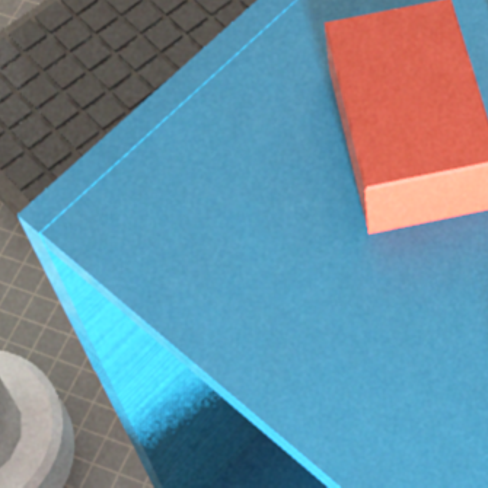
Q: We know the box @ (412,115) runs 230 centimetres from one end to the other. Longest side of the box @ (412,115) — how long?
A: It looks closer to 6.8 centimetres, so I'd double-check that 230 centimetres.
